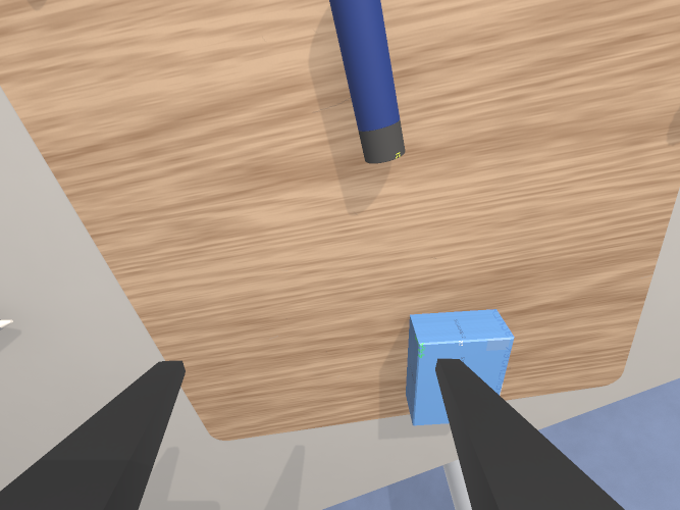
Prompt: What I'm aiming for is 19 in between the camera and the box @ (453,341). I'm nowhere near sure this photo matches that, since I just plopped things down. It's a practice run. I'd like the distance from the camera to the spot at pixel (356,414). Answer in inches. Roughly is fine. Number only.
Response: 10

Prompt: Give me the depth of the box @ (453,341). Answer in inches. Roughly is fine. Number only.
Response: 8

